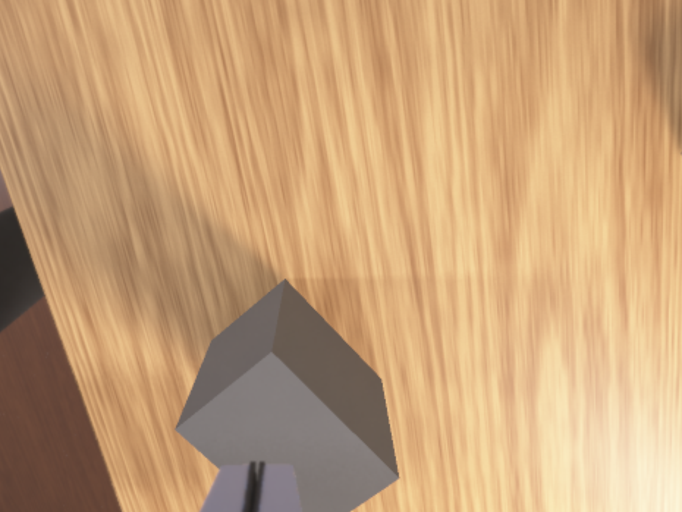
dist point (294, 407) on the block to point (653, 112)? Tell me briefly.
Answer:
I'd say 19.1 cm.
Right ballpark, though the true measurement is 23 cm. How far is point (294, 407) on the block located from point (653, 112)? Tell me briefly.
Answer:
I get 23 cm.
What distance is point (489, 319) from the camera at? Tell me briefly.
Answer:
33.5 cm from the camera.
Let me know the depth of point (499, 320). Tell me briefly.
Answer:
It's 33.6 cm away.
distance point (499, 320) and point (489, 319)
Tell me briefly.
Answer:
Straight line: 0.6 cm.
